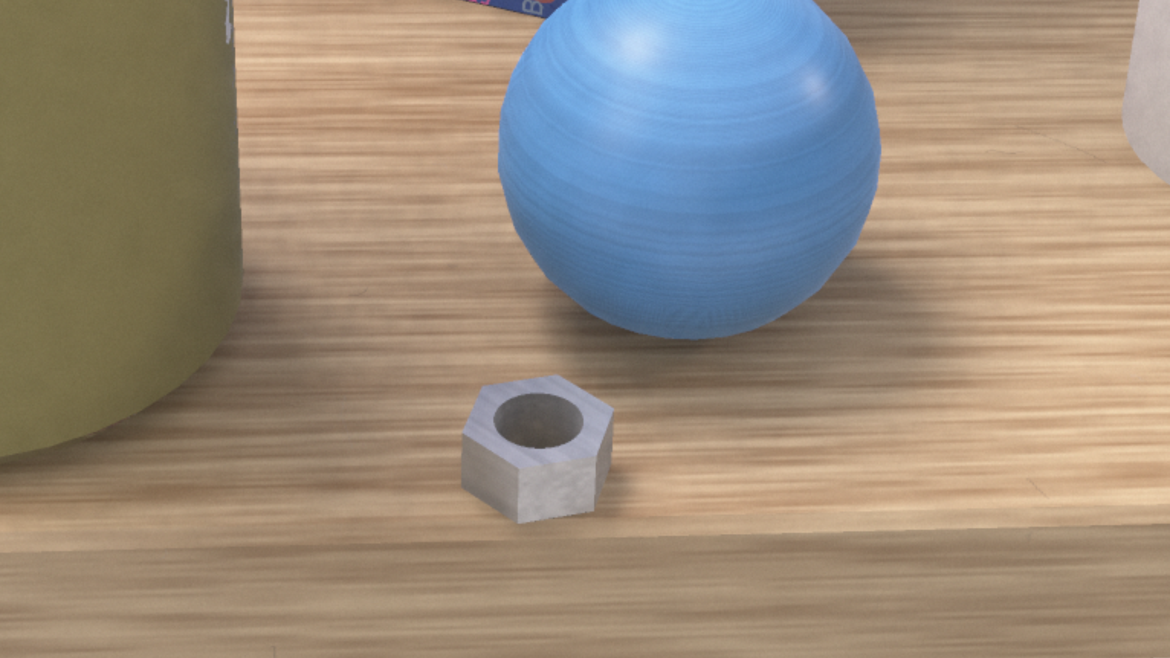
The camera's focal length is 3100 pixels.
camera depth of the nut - 17.5 inches
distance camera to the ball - 17 inches
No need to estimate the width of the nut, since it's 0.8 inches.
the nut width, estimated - 0.8 inches
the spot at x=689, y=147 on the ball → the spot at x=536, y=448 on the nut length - 1.9 inches
